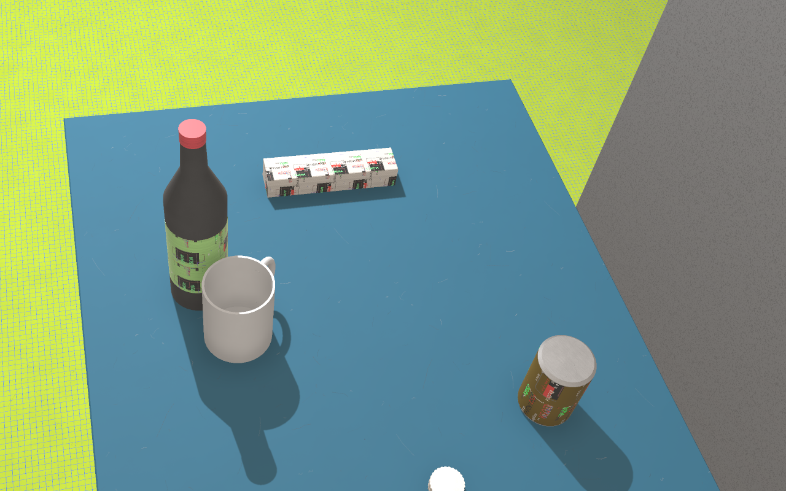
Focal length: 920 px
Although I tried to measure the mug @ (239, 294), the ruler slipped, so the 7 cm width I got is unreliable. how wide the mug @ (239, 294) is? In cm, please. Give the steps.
Depth ≈ 111.8 cm
Edge pixels: (202, 308), (273, 310)
Apparent size = √((273 − 202)² + (310 − 308)²) = 71 px
Actual size = depth × apparent size ÷ focal length = 111.8 × 71 ÷ 920 = 8.6 cm
